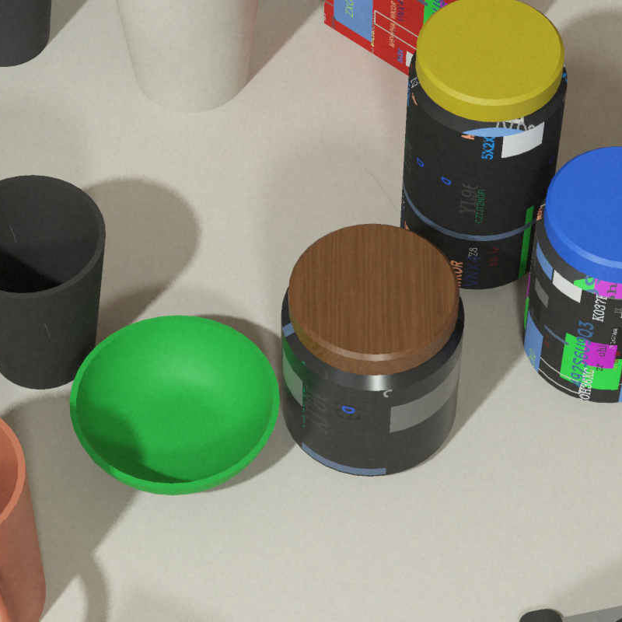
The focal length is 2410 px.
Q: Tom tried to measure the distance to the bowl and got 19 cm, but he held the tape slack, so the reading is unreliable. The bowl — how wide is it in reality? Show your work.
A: Depth ≈ 110.3 cm
Endpoints: (97, 465), (251, 342)
Apparent span = sqrt((251 - 97)^2 + (465 - 342)^2) = 197 px
Physical span = depth * apparent span / focal length = 110.3 * 197 / 2410 = 9.0 cm
